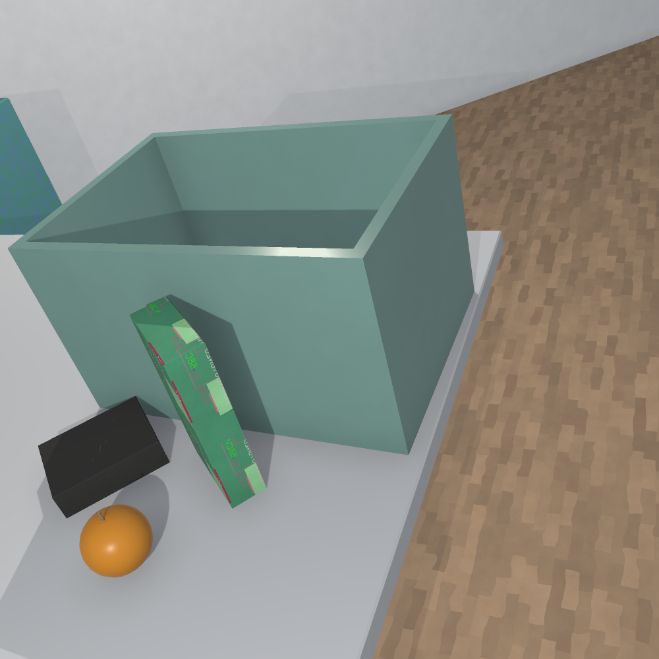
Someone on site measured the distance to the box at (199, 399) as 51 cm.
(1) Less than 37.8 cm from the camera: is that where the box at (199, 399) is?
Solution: No
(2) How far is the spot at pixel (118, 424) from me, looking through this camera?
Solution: 64.8 cm
